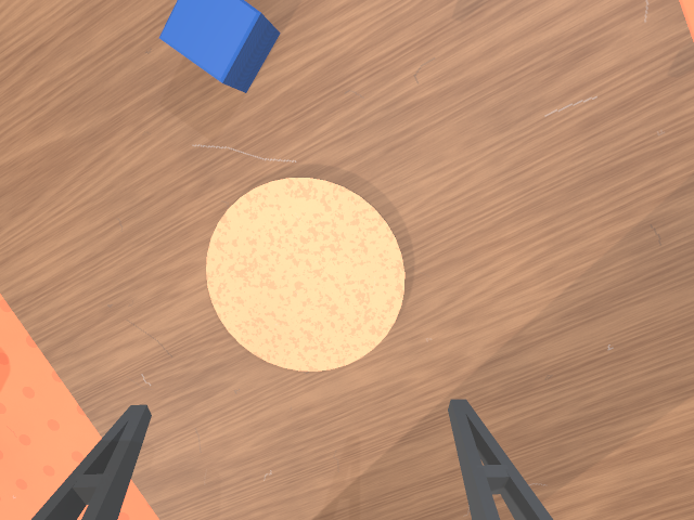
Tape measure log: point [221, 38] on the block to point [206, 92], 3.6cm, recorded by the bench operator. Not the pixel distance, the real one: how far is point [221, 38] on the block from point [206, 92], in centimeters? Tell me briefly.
Straight line: 3.6cm.
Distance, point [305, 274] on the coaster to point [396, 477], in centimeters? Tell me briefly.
11.6cm
